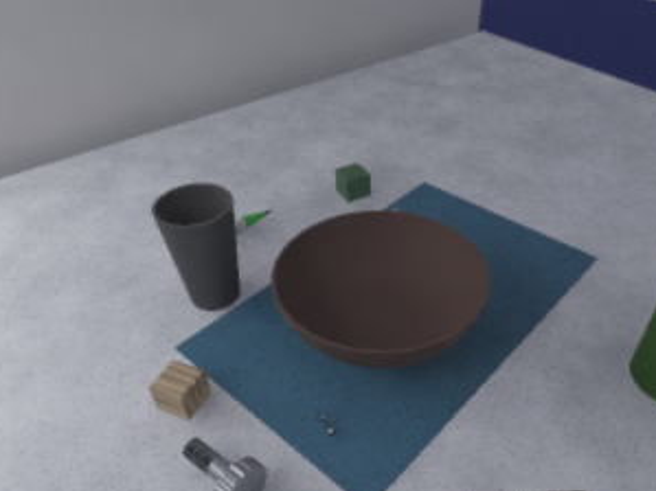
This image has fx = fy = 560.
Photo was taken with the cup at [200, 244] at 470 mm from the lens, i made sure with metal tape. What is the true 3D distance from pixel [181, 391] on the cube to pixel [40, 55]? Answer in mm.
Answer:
505 mm
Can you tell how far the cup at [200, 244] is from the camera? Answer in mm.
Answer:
470 mm
